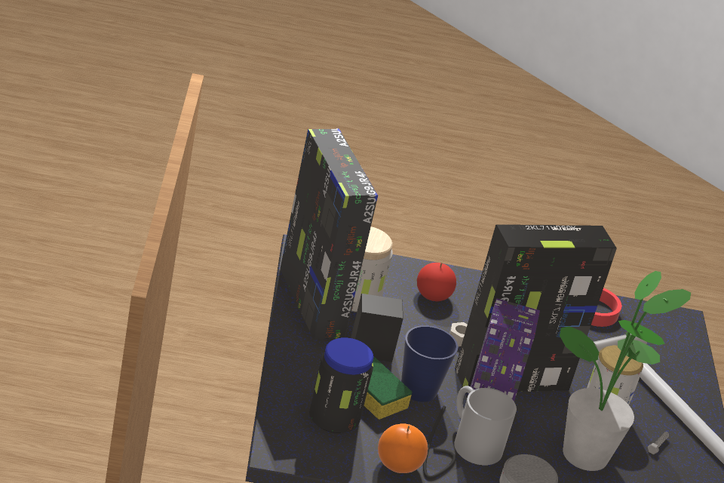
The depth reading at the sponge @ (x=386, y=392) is 261 cm.
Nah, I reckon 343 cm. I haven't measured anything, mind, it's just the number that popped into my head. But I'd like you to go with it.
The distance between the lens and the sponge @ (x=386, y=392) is 261 cm.
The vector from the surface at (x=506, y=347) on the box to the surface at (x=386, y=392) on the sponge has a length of 21 cm.
